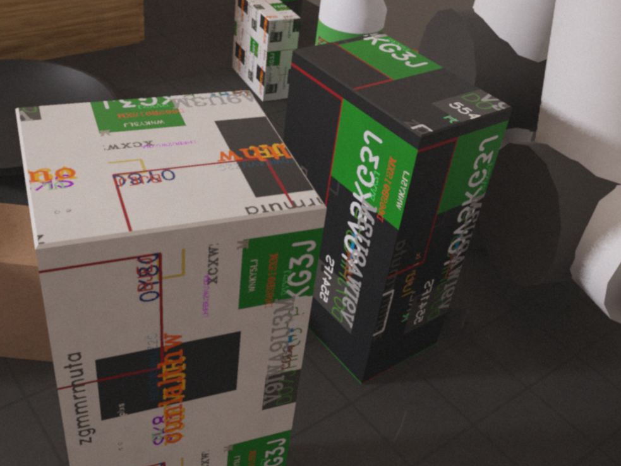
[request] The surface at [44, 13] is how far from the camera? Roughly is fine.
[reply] 25 inches
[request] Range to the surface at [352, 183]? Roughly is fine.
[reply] 14 inches
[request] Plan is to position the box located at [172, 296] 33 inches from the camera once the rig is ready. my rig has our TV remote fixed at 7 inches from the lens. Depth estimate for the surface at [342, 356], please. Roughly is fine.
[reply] 16 inches
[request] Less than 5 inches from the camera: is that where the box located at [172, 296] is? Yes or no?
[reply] no
